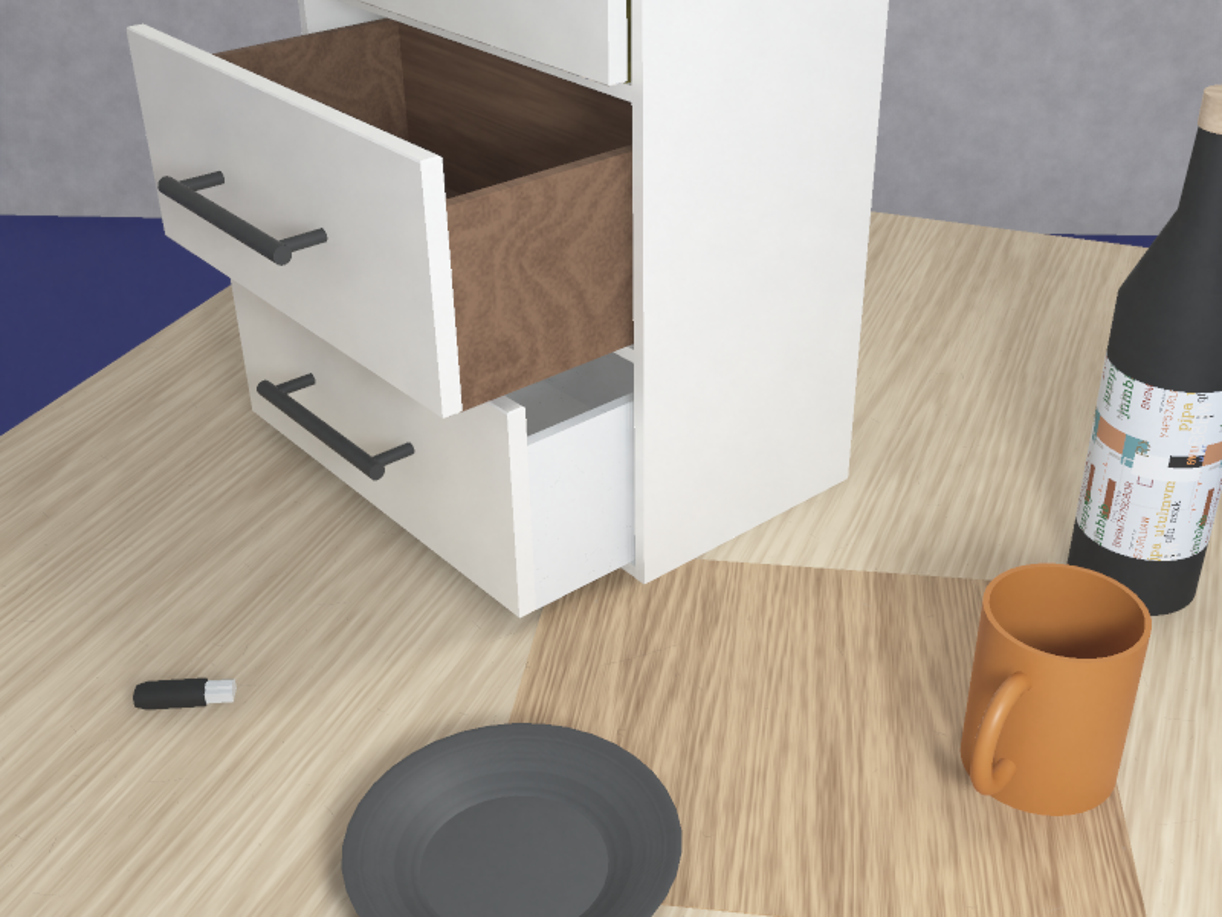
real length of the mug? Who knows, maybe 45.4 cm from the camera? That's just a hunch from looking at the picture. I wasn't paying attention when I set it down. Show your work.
Depth ≈ 70.7 cm
Endpoints: (1034, 811), (1075, 566)
Apparent span = √((1075 - 1034)² + (811 - 566)²) = 248 px
Focal length ≈ 1420 px
True span = depth × apparent span / focal length = 70.7 × 248 / 1420 = 12.3 cm
